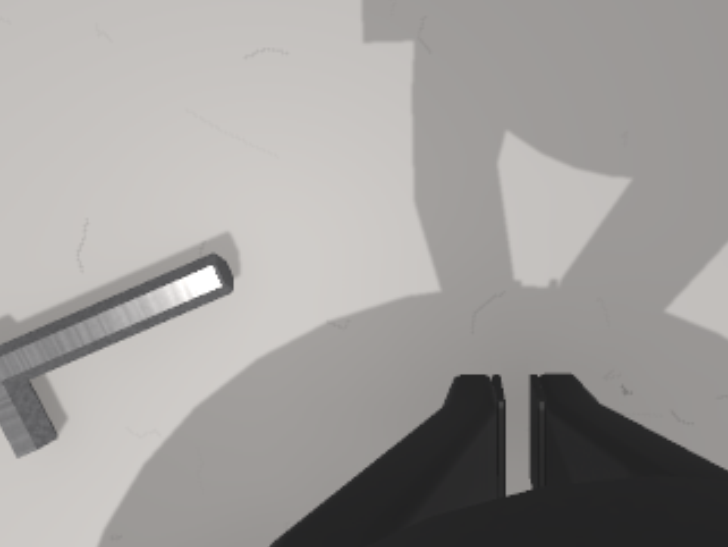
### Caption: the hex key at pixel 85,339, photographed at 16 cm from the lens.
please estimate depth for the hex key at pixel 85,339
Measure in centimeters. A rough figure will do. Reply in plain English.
The camera is separated from the hex key at pixel 85,339 by 16 cm.

